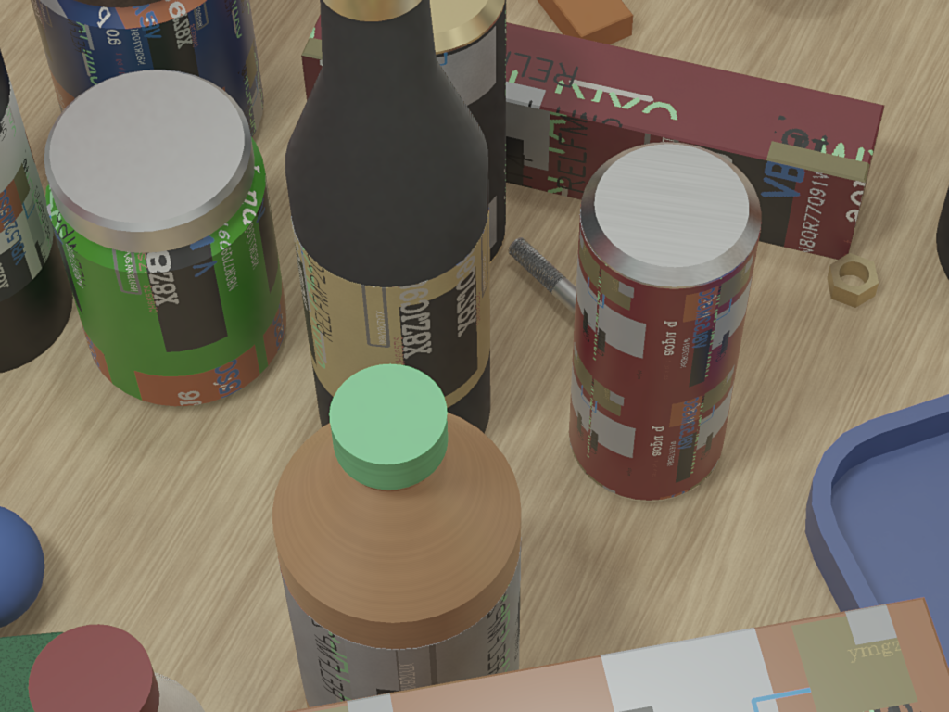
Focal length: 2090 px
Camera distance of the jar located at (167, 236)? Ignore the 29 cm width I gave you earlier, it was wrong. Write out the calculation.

True size ~ 6.9 cm
Edge pixels: (64, 268), (270, 207)
Size in pixels = sqrt((270 - 64)**2 + (268 - 207)**2) = 215 px
Distance from the camera = focal length * true size / size in pixels = 2090 * 6.9 / 215 = 67.1 cm
